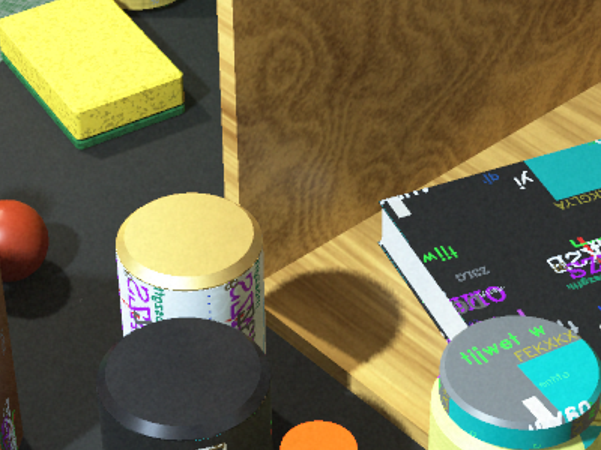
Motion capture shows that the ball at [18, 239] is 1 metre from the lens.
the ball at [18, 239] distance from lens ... 1 metre
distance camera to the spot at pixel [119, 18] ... 1.157 metres
